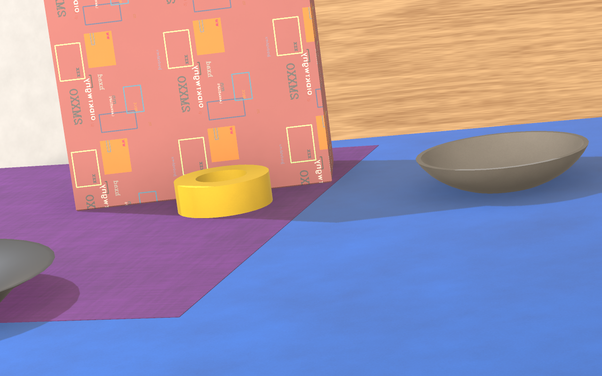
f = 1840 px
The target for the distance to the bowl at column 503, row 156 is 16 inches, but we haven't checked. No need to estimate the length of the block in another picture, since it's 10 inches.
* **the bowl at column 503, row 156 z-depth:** 45 inches
